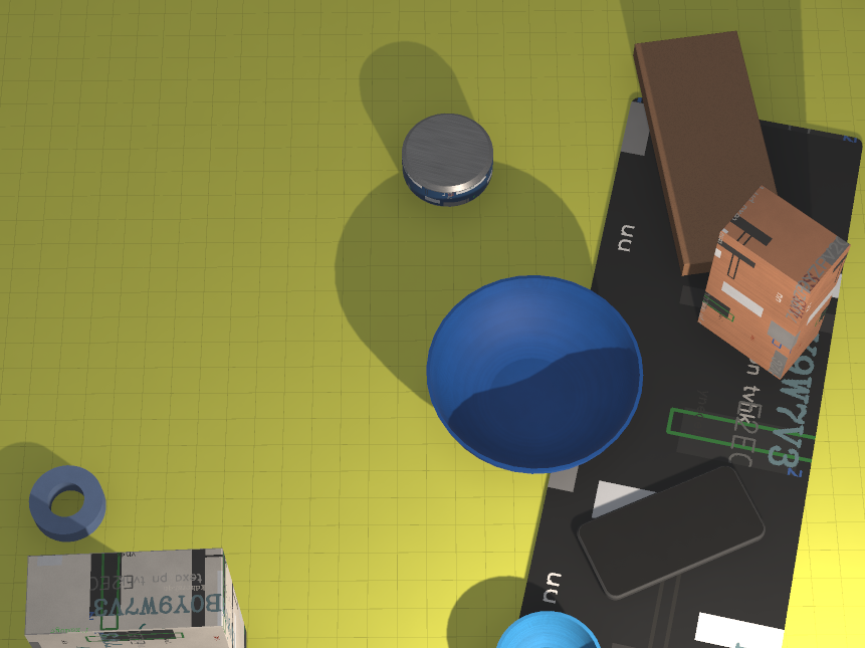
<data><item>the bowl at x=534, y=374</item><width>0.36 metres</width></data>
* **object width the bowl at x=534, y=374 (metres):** 0.36
